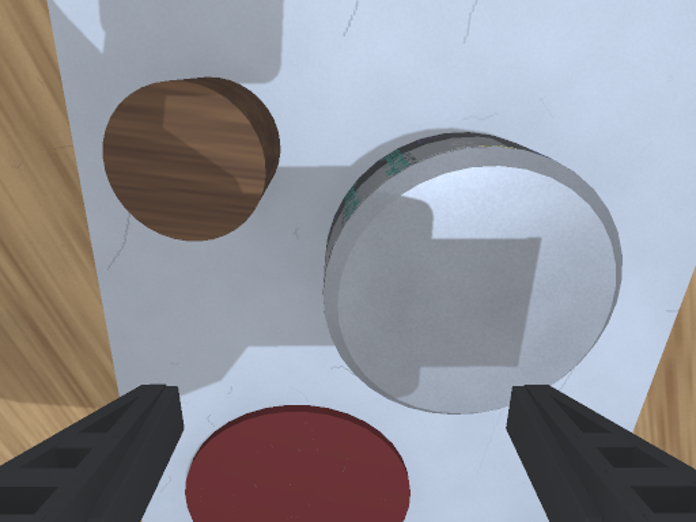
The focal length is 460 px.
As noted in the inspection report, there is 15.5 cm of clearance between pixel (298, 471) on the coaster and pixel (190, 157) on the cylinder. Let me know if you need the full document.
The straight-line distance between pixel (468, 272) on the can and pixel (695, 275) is 11.2 cm.
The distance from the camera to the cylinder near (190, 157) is 12.4 cm.
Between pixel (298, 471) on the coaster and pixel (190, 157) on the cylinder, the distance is 15.5 cm.
